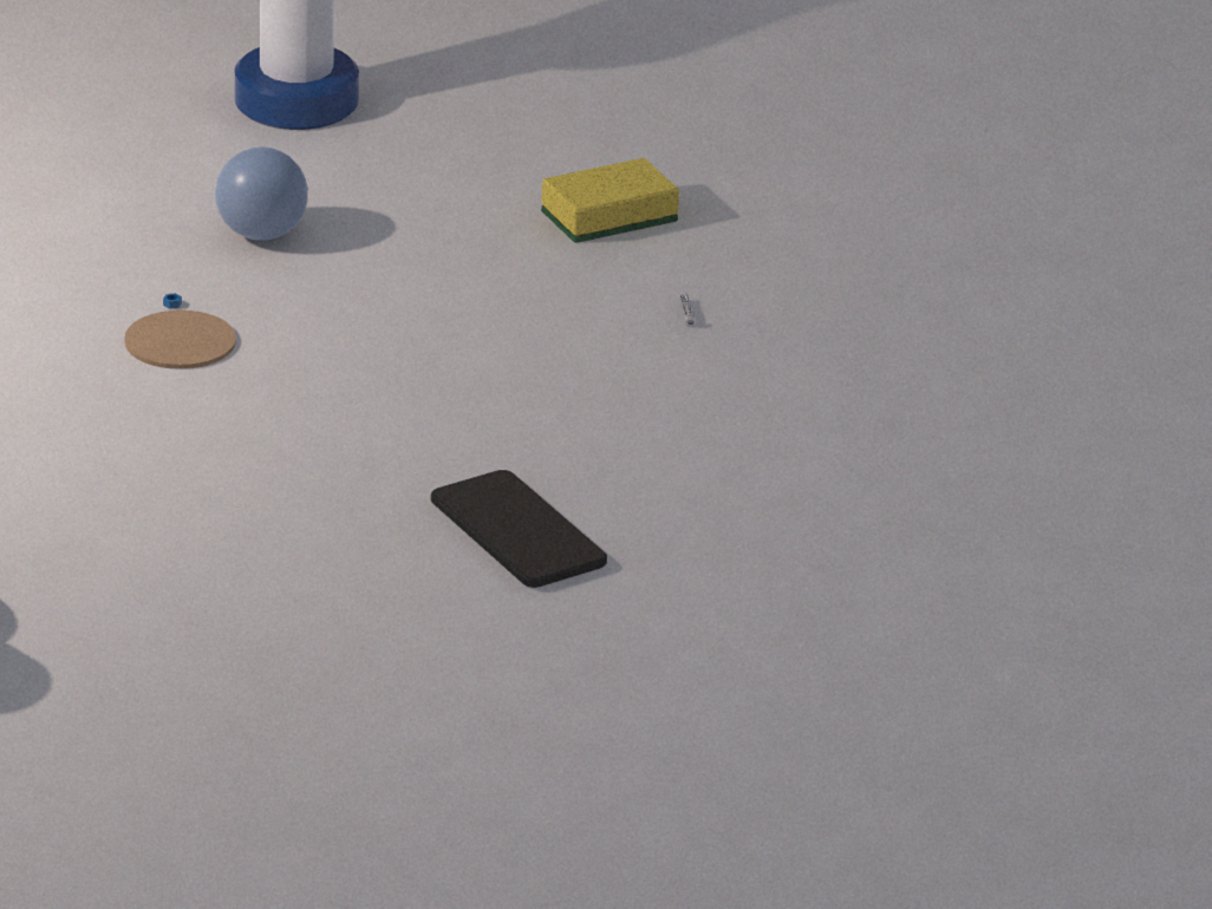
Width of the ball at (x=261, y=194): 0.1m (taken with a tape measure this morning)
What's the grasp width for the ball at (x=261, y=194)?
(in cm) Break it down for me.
Real size = 10.0 cm (from the question)
There's nothing to calculate: the width is 10.0 cm.
